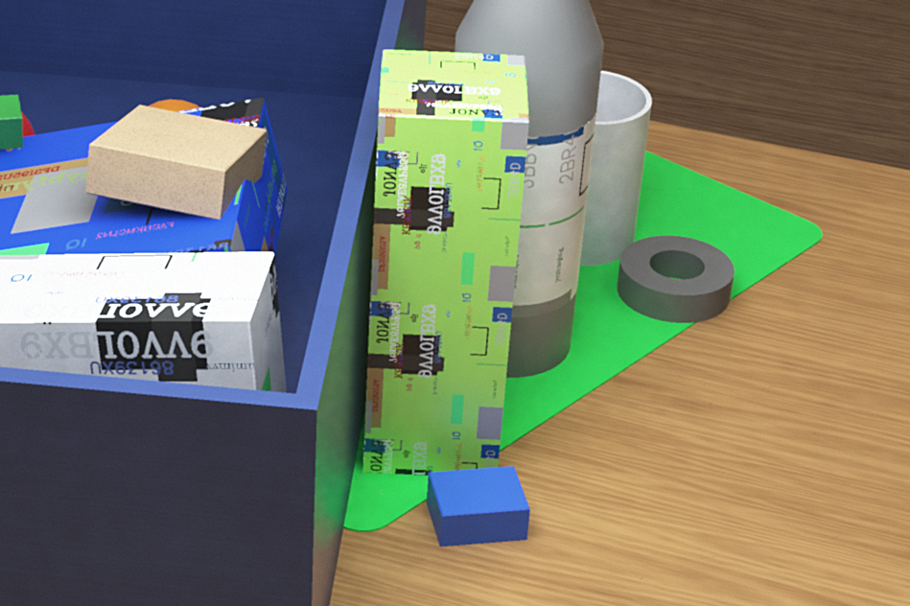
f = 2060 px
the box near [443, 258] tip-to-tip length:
8.4 in
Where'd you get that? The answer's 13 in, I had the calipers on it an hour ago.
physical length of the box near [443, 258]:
13 in
